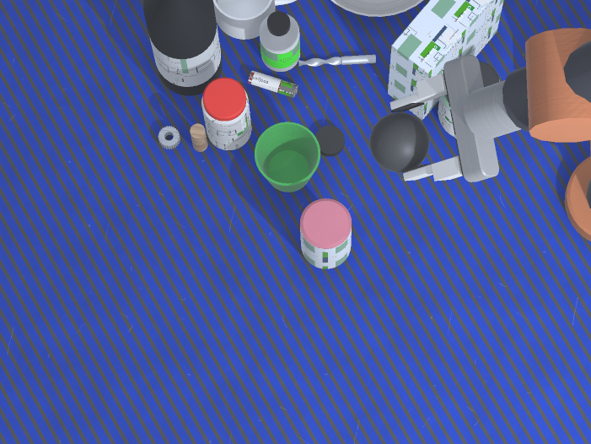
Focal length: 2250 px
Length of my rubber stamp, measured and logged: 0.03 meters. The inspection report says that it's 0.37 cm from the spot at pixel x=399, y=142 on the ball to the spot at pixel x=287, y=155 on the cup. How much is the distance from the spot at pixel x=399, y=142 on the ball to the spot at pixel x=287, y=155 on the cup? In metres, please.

That 0.37 cm doesn't fit this picture. I'd estimate 0.37 meters.

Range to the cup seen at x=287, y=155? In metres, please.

3.01 meters.

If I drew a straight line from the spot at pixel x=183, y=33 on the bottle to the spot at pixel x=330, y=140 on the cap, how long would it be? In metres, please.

0.3 meters.

